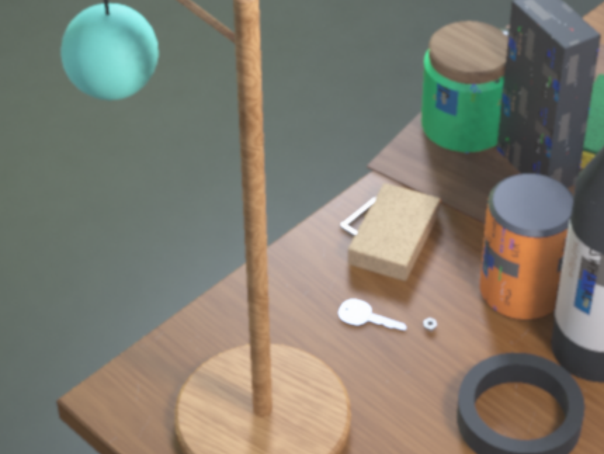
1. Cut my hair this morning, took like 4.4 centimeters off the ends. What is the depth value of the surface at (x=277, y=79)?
Along the camera's viewing axis, the surface at (x=277, y=79) is 273.8 centimeters out.
